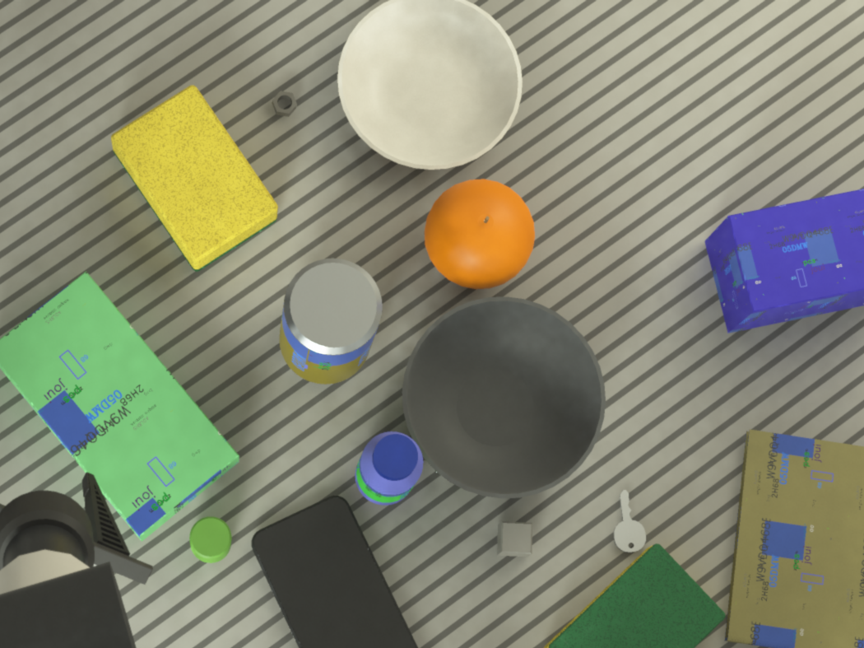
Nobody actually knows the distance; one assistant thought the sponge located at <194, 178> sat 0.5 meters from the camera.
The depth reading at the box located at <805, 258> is 1.5 meters.
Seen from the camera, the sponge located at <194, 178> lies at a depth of 1.5 meters.
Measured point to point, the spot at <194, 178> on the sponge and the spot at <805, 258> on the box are 0.4 meters apart.
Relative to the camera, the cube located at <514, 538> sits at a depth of 1.5 meters.
